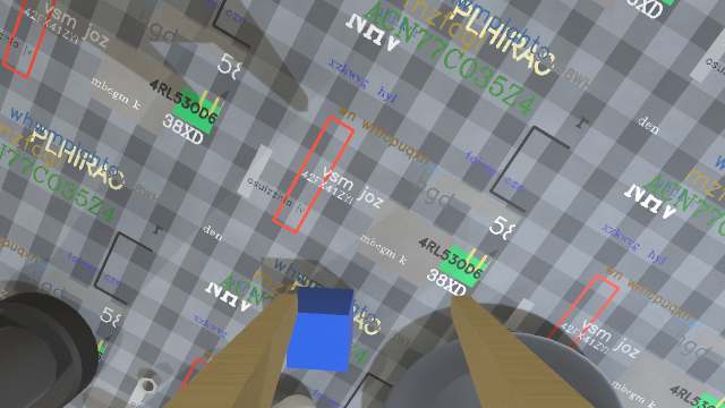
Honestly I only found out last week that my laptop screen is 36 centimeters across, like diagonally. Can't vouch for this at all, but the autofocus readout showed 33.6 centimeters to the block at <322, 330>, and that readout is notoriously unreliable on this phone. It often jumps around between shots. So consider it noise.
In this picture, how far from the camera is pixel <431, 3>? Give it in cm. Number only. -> 24
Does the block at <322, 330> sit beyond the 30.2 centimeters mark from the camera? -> No.
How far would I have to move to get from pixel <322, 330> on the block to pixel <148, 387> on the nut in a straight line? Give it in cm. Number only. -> 16
